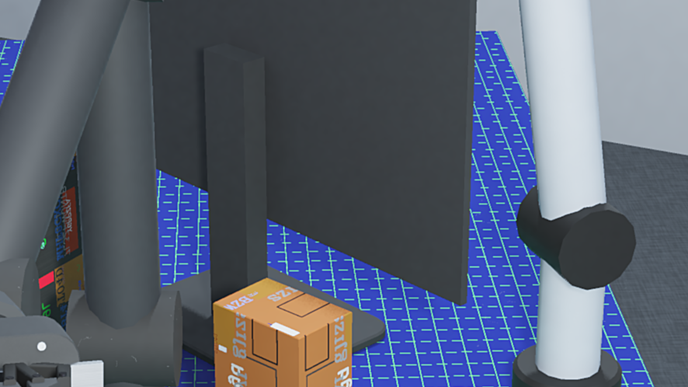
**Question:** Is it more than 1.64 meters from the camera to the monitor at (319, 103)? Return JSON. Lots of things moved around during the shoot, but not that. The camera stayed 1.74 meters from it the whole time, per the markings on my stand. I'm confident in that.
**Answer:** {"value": true}

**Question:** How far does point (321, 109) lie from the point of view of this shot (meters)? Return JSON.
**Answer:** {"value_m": 1.74}

